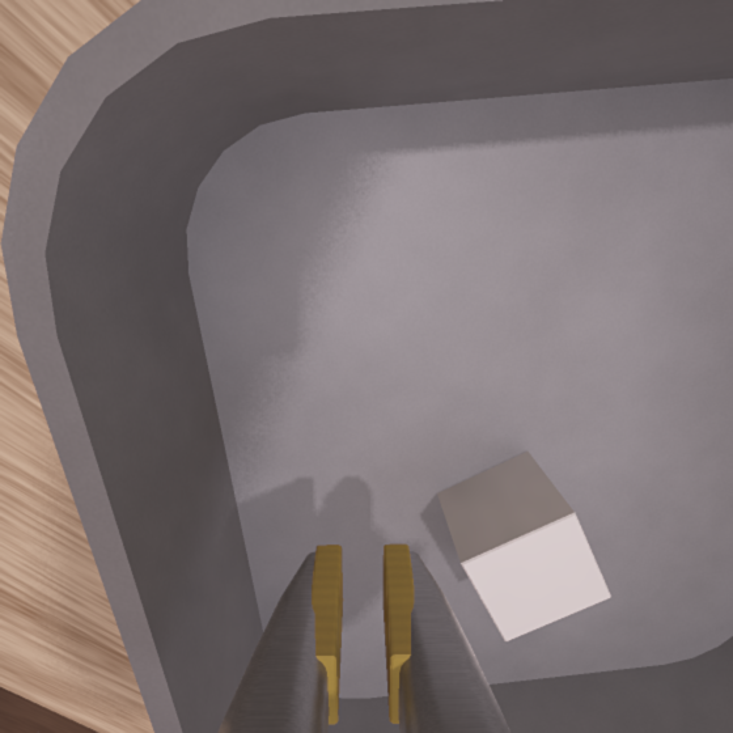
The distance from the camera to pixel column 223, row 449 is 17.2 cm.
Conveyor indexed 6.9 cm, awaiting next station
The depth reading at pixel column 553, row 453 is 18.4 cm.
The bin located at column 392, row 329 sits 16.3 cm from the camera.
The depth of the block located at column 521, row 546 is 14.8 cm.
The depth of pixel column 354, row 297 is 15.9 cm.
